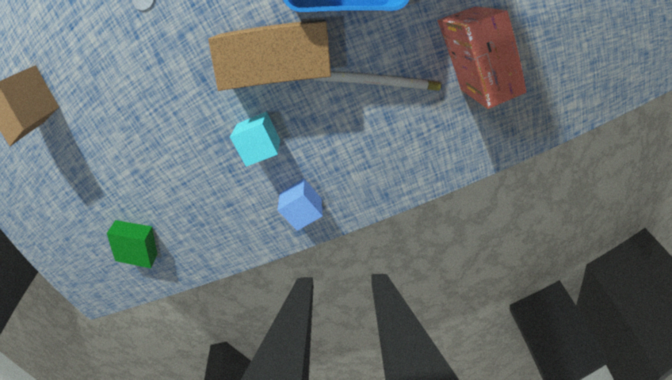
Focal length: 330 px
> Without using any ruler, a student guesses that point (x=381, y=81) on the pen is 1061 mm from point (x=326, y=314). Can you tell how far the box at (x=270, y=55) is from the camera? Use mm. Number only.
243
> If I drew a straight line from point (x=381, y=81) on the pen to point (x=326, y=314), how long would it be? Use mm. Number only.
1434
